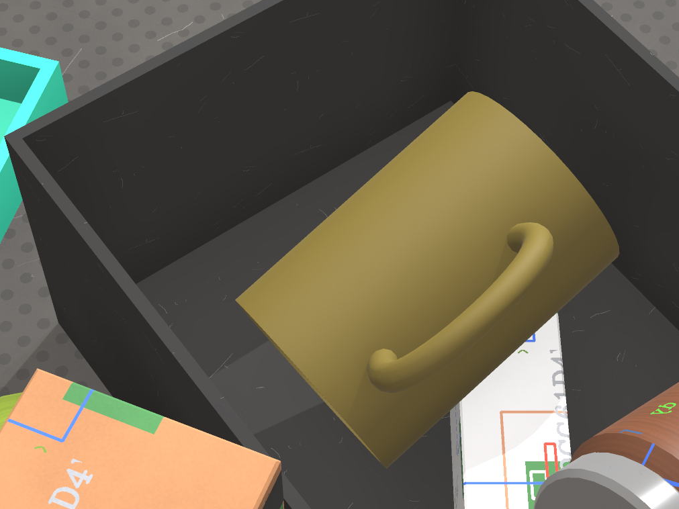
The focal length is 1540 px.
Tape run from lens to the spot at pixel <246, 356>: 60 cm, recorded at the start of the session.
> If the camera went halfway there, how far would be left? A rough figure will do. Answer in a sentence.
That comes to 30 cm.
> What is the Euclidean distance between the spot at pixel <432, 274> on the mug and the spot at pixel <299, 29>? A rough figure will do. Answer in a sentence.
It comes to 12 cm.
